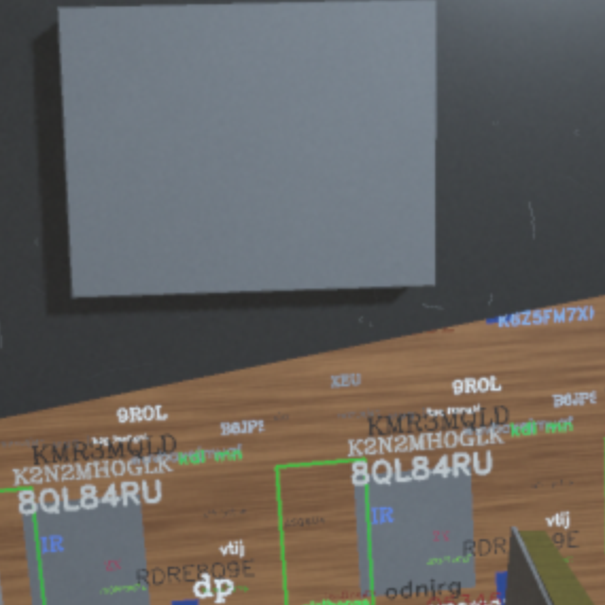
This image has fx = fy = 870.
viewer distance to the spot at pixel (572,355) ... 16.8 inches.
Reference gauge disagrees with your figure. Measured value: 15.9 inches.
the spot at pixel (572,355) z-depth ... 15.9 inches.
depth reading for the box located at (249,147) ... 13.4 inches.
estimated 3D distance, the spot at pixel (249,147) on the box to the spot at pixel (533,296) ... 5.7 inches.
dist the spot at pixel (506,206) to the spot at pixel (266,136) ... 4.5 inches.
